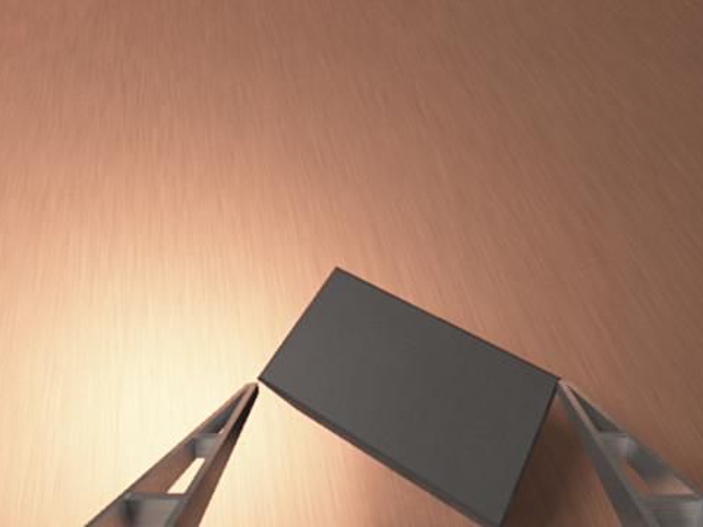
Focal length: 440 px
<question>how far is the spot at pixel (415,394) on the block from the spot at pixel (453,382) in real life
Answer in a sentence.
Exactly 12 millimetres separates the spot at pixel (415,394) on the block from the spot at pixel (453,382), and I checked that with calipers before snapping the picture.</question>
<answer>In the real scene, the spot at pixel (415,394) on the block and the spot at pixel (453,382) are separated by 12 millimetres, point to point.</answer>
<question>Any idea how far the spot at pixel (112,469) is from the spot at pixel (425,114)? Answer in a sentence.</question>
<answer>The direct distance between the spot at pixel (112,469) and the spot at pixel (425,114) works out to 231 millimetres.</answer>
